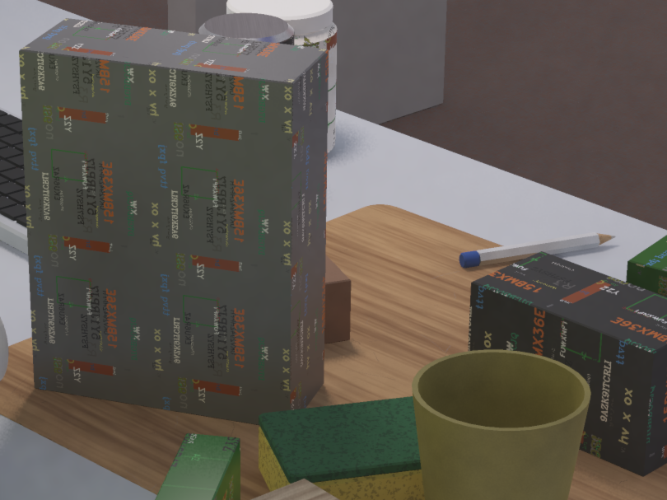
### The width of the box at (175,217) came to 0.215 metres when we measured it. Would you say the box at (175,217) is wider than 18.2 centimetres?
Yes.

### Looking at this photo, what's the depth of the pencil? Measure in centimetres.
Roughly 190.4 centimetres.

